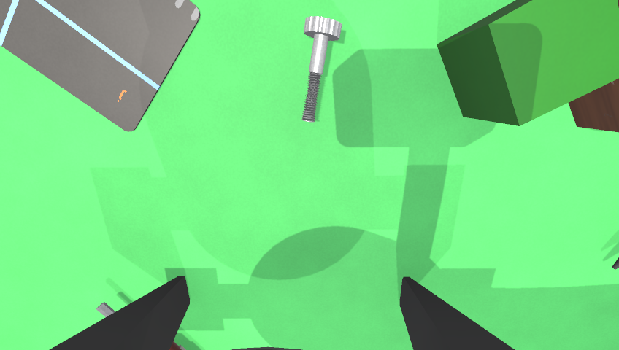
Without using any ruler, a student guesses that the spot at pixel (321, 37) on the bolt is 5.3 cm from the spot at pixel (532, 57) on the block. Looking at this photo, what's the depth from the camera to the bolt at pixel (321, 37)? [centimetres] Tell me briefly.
I'd estimate 8.4 centimeters.
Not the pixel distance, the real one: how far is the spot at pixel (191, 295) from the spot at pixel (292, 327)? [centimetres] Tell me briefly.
About 5.2 centimeters apart.
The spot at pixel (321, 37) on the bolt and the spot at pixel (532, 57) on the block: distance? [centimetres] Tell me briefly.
Straight line: 5.8 centimeters.
